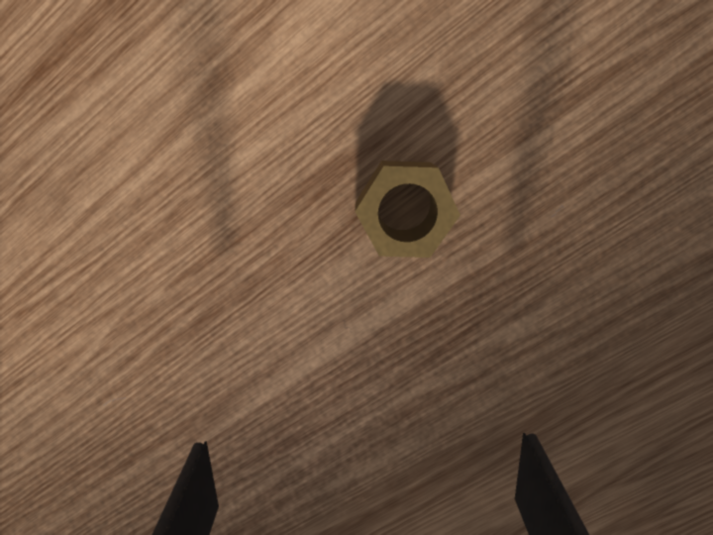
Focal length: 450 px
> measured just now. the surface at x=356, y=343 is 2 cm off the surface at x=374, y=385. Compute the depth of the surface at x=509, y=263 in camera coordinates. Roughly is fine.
16 cm
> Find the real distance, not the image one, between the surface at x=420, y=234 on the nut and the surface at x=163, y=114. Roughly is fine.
9 cm
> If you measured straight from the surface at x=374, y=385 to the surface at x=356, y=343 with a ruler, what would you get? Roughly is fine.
2 cm
